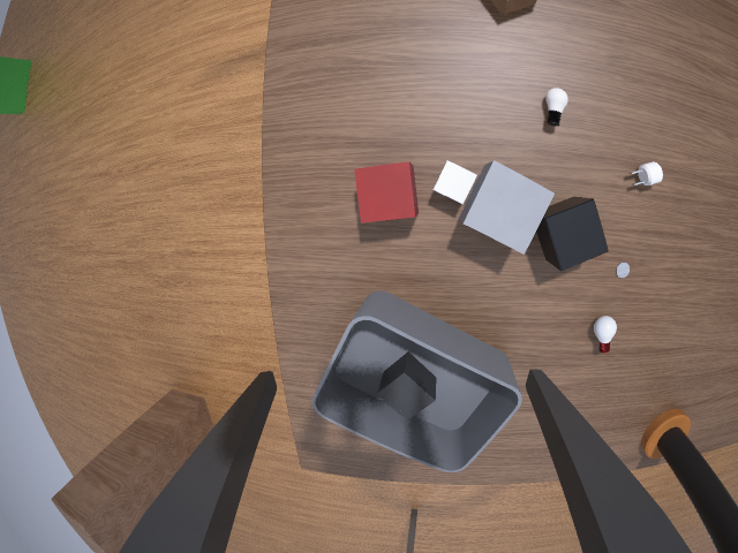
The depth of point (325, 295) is 398 millimetres.
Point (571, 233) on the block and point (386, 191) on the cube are 176 millimetres apart.
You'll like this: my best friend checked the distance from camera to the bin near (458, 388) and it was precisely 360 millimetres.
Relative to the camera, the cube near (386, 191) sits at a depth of 278 millimetres.
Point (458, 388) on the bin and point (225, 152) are 1161 millimetres apart.
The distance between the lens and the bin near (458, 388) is 360 millimetres.
